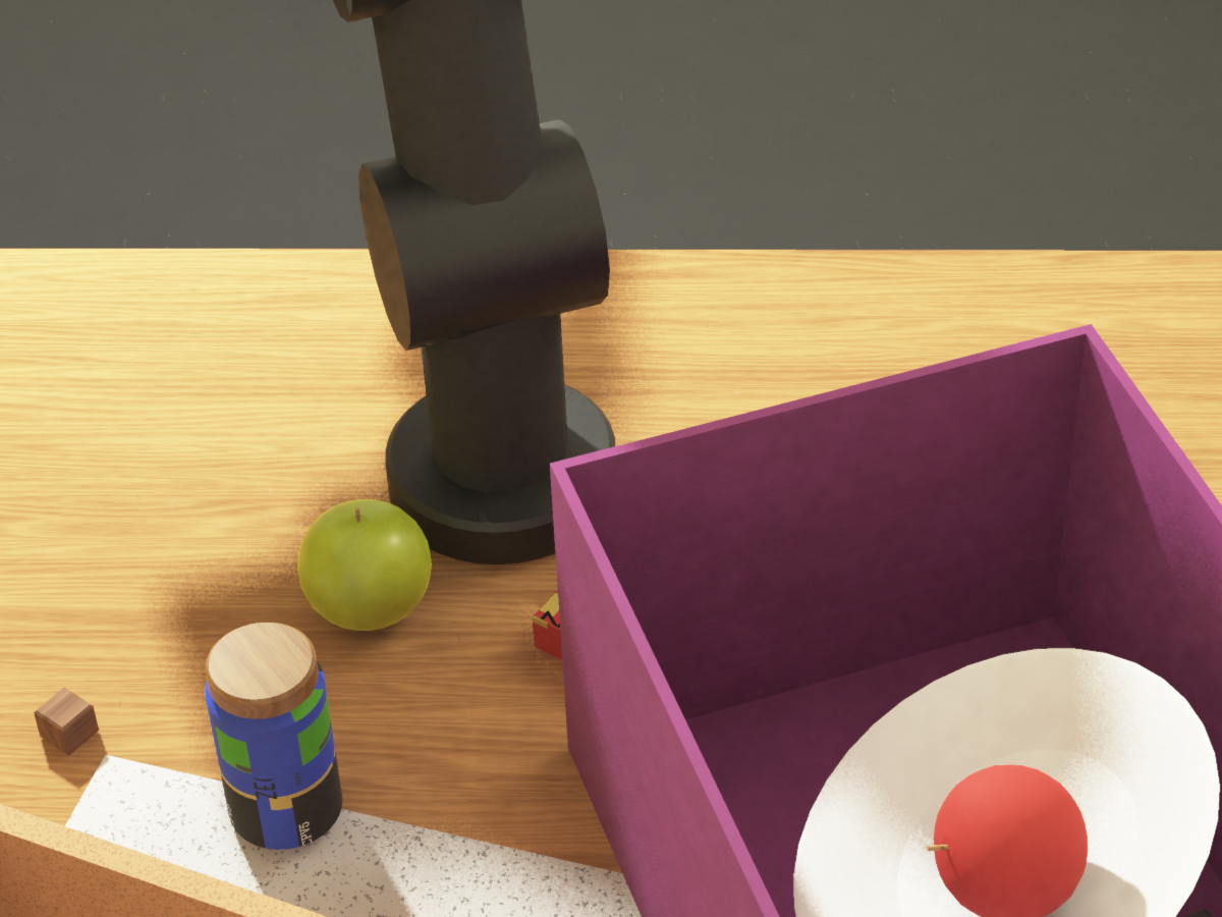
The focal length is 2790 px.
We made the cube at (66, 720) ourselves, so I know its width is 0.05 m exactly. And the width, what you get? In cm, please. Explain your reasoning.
Real size ≈ 5.0 cm (given)
No estimate is needed, so the answer is 5.0 cm.
